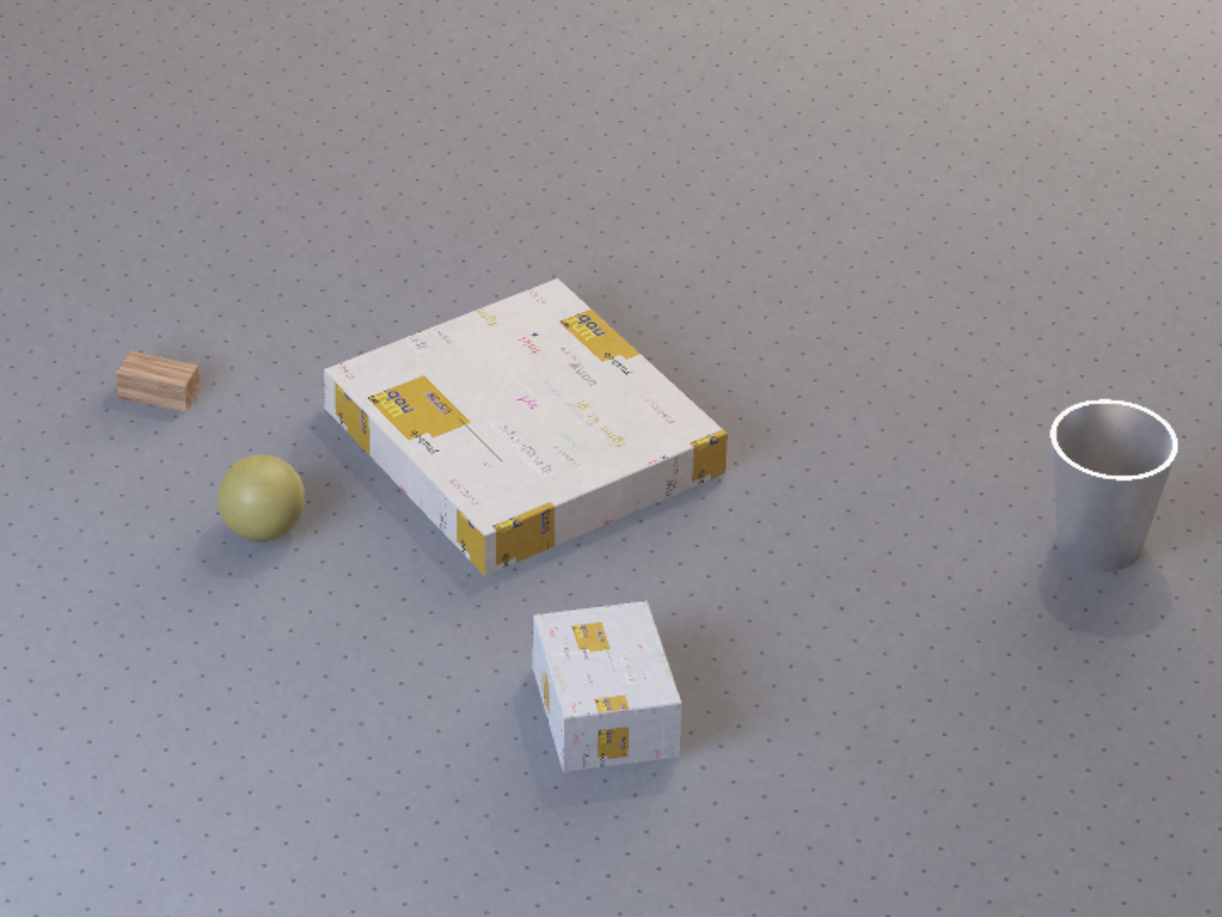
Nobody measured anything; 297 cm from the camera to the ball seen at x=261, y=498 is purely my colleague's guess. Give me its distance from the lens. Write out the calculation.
Real size ≈ 5.6 cm
Edges: (219, 498), (304, 498)
Size in the image = 304 - 219 = 85 px
Focal length ≈ 3440 px
Depth = focal length × real size / size in the image = 3440 × 5.6 / 85 = 226.6 cm
